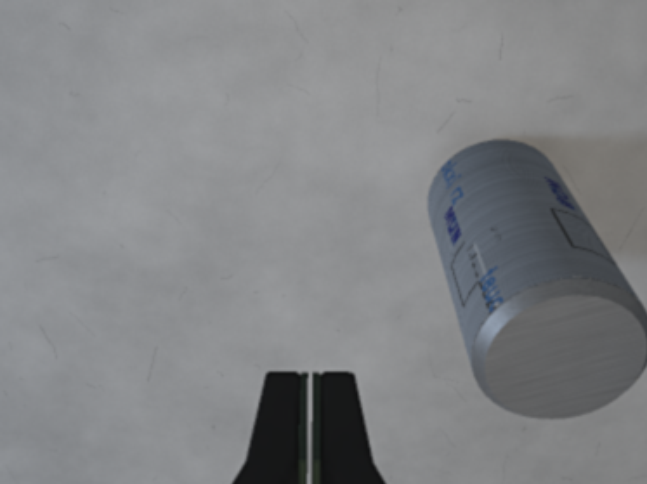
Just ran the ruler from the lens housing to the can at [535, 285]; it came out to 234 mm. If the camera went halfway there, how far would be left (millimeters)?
It works out to 117 mm.

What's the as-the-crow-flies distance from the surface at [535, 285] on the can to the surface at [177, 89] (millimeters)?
162 mm

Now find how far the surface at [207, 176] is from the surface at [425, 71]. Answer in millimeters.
Straight line: 103 mm.

